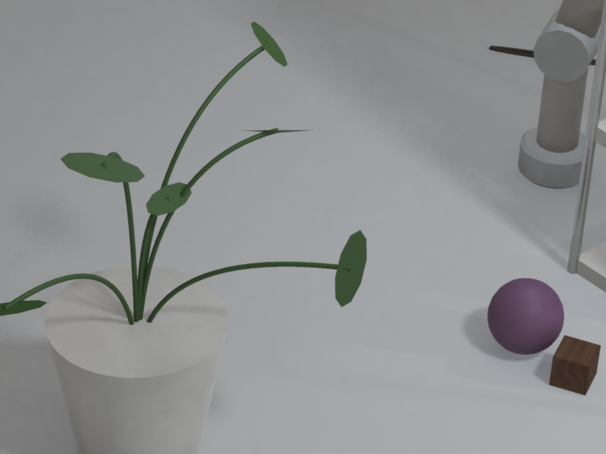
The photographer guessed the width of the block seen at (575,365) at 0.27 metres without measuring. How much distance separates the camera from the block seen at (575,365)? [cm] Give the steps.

Real span ≈ 3.9 cm
Endpoints: (553, 358), (596, 371)
Span in pixels = √((596 - 553)² + (371 - 358)²) = 45 px
Focal length ≈ 1980 px
Distance from the camera = focal length × real span / span in pixels = 1980 × 3.9 / 45 = 171.6 cm
